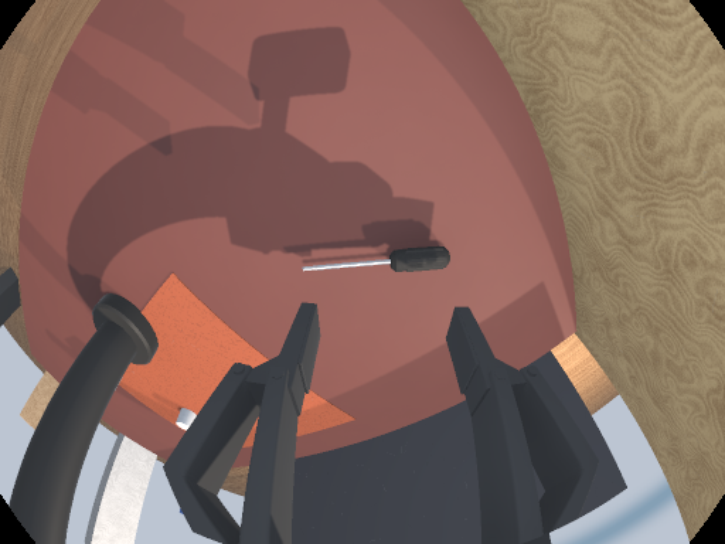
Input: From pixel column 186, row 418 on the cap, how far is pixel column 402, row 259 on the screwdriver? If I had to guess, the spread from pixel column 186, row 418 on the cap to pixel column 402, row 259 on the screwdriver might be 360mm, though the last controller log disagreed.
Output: ~376mm
